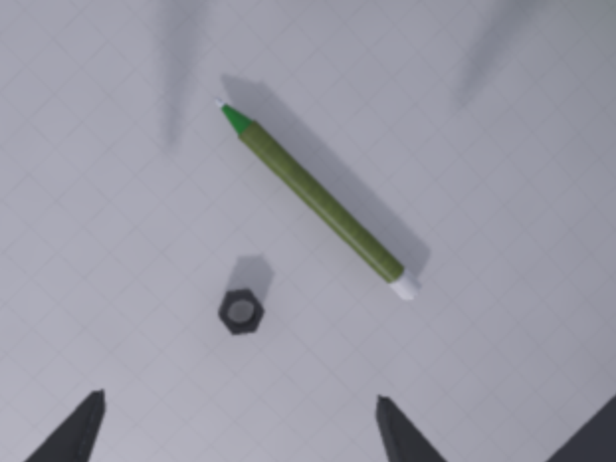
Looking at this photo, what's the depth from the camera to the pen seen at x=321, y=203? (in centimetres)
22.2 centimeters
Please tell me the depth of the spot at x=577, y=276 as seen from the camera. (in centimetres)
26 centimeters
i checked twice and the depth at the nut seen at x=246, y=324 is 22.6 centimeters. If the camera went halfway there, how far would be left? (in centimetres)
11.3 centimeters
